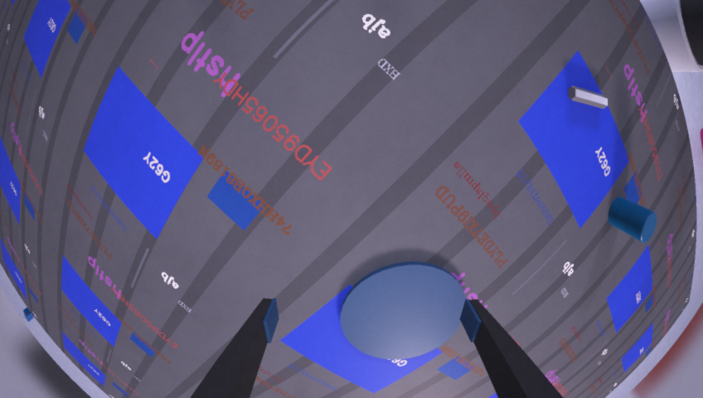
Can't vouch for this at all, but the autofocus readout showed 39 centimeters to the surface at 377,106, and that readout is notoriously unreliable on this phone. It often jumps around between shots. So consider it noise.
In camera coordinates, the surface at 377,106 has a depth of 13.2 centimeters.
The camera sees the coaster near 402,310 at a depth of 16.3 centimeters.
